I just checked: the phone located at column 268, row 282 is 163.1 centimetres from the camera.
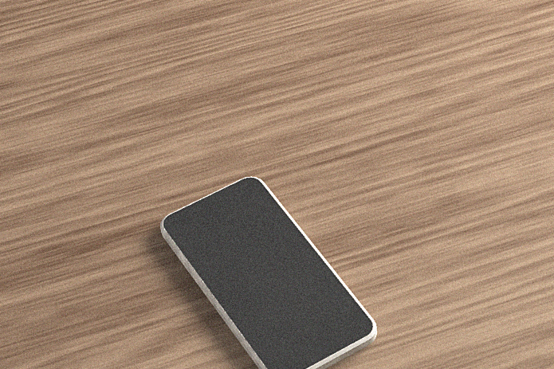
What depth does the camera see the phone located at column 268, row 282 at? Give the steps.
Distance ≈ 163.1 cm, as given
Answer: 163.1 cm
